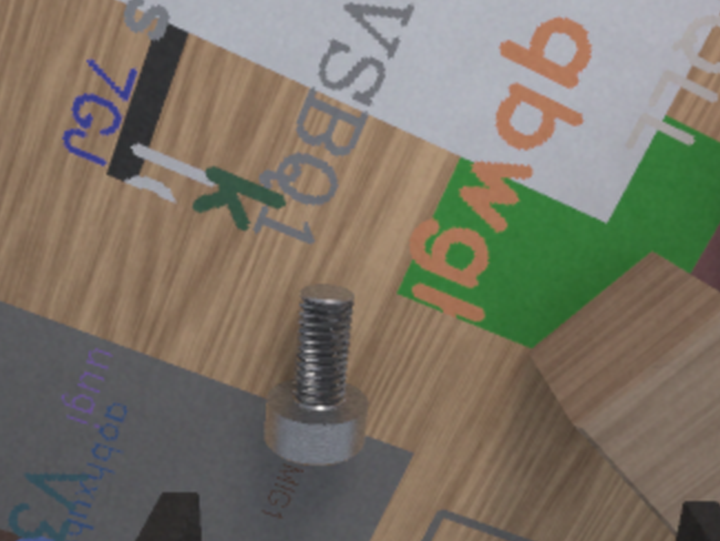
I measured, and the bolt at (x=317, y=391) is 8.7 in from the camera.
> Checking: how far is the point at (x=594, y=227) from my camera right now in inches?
That's 9.1 in.
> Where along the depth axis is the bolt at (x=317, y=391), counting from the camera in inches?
8.7 in from the camera.
